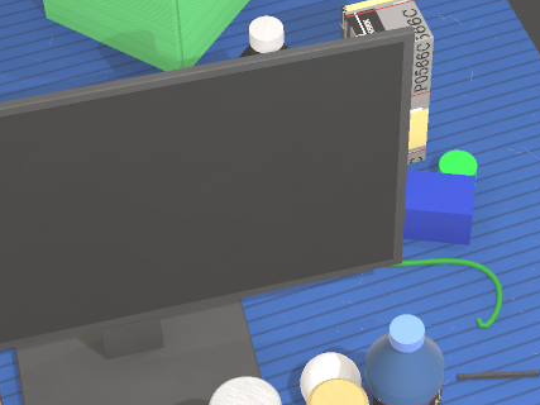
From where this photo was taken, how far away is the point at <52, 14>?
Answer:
1.87 m.
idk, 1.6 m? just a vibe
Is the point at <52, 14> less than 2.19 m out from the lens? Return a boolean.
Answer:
True
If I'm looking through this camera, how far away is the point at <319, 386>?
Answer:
1.42 m.
